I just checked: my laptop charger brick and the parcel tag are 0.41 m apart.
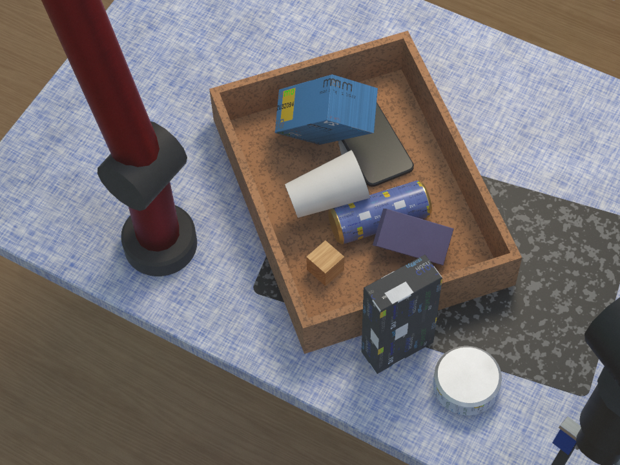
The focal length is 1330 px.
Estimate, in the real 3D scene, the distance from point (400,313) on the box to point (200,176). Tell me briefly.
Roughly 0.42 m.
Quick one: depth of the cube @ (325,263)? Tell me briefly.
Somewhere near 1.76 m.
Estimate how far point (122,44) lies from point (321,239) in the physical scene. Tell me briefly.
Around 0.46 m, point to point.
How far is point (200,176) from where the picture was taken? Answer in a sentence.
Point (200,176) sits about 1.89 m away.
